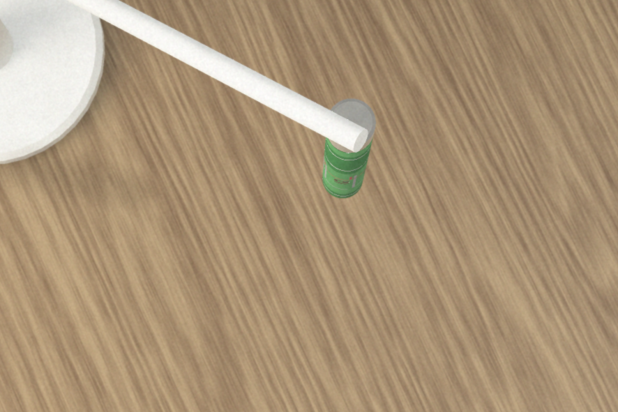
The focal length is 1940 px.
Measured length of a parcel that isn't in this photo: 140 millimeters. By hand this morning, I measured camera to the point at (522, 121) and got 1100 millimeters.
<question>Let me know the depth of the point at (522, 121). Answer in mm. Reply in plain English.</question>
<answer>That's 1100 millimeters.</answer>
